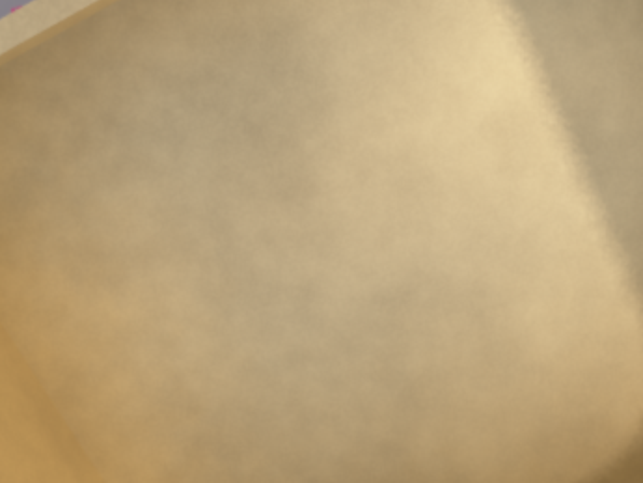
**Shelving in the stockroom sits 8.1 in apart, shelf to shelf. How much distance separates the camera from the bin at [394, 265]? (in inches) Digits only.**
11.1

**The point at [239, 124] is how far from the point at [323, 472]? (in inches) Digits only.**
4.3

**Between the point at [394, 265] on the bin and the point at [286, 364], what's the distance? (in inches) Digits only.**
1.7

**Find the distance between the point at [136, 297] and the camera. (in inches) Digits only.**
11.2

